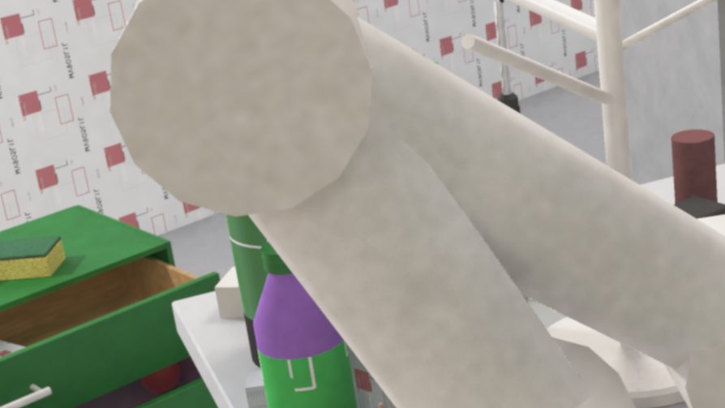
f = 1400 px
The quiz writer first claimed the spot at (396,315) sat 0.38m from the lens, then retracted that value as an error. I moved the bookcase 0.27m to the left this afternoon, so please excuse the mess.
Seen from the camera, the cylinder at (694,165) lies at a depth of 1.15m.
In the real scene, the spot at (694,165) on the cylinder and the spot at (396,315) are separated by 0.67m, point to point.
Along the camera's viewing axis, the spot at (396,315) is 0.54m out.
